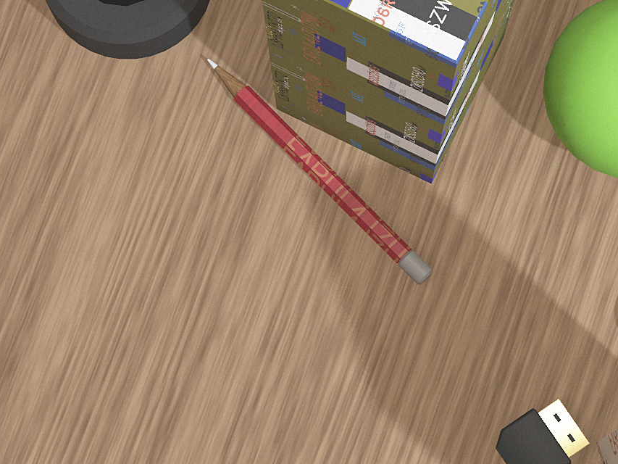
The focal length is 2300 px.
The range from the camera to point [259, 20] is 98.4 cm.
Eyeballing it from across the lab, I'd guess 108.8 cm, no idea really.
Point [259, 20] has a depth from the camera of 98.4 cm.
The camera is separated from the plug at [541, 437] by 94.3 cm.
